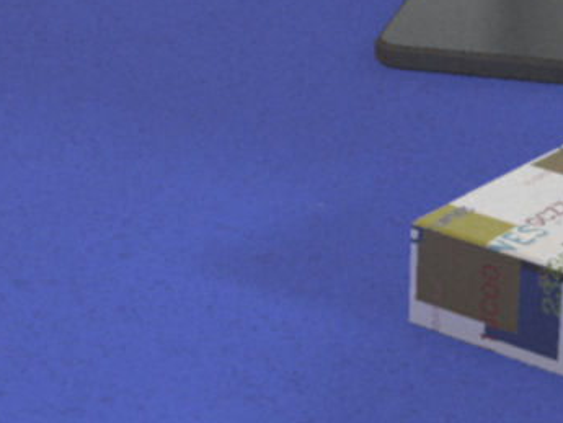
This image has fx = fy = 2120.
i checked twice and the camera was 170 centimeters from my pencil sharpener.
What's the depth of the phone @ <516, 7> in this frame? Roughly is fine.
71 centimeters

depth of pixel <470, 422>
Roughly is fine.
46 centimeters

